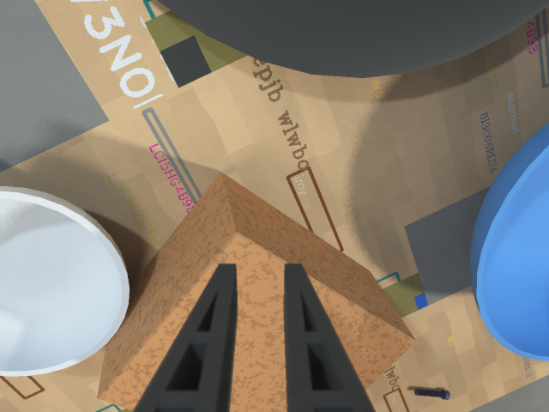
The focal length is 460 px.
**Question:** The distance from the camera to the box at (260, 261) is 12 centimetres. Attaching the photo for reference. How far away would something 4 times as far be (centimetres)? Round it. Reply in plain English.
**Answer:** Going by the figure you gave, it's 48 centimetres.

